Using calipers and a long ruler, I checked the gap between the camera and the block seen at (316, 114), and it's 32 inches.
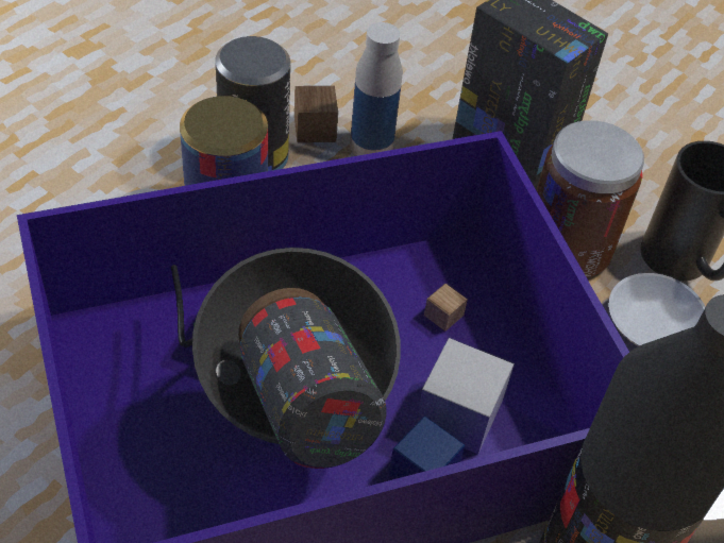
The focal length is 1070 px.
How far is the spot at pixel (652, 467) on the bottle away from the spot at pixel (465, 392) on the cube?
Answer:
The distance from the spot at pixel (652, 467) on the bottle to the spot at pixel (465, 392) on the cube is 7.2 inches.
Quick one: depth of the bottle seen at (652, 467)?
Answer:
The depth at the bottle seen at (652, 467) is 18.4 inches.
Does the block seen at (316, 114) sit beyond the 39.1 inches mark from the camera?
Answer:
no
